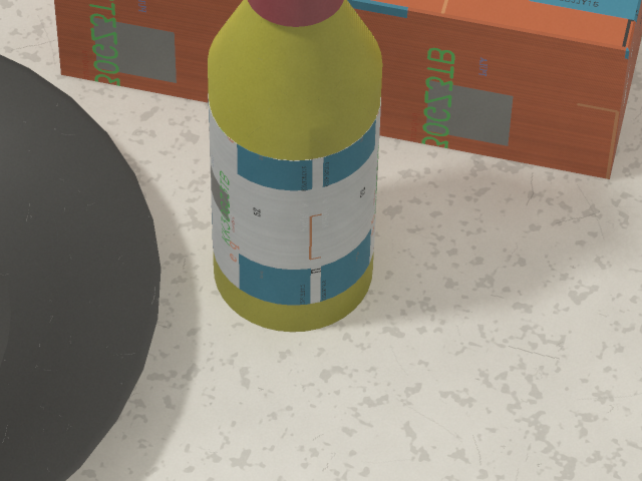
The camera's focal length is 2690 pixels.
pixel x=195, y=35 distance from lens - 0.93 m
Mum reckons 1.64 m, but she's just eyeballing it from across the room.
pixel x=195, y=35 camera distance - 0.93 m
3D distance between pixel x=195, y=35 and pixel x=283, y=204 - 0.11 m
